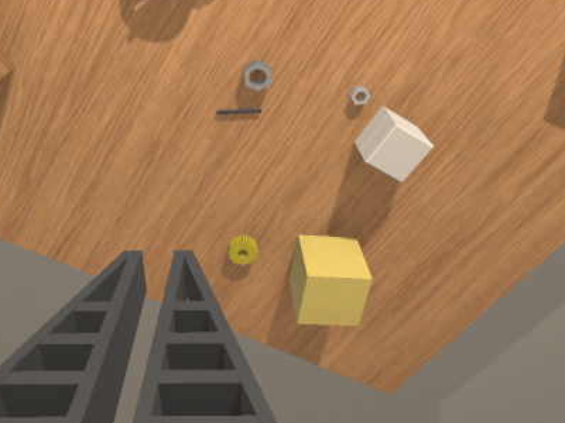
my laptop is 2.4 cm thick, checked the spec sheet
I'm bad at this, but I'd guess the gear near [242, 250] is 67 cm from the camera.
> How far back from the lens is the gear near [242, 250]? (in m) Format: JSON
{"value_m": 0.457}
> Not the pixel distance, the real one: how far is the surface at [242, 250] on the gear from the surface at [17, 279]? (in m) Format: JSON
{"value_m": 1.118}
